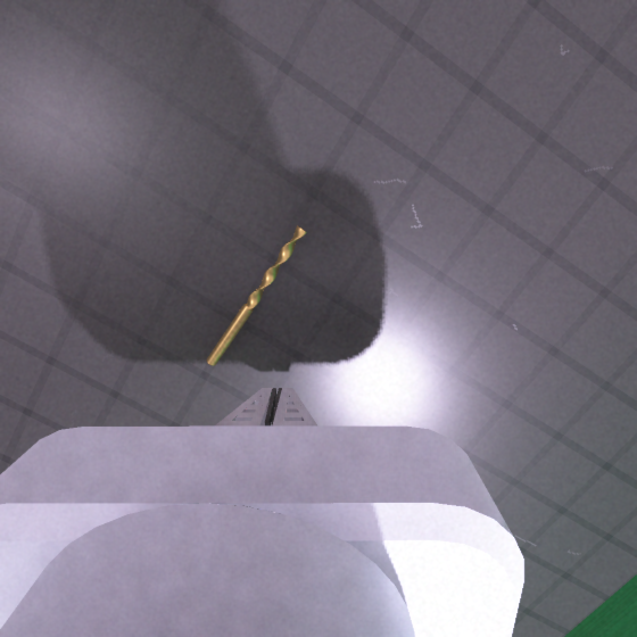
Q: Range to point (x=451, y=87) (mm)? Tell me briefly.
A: I'd estimate 137 millimetres.
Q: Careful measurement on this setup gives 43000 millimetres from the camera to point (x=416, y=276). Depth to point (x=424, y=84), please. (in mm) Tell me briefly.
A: The camera is 137 millimetres from point (x=424, y=84).
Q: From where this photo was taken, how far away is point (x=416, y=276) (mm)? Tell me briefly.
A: That 43000 millimetres doesn't fit this picture. I'd estimate 157 millimetres.
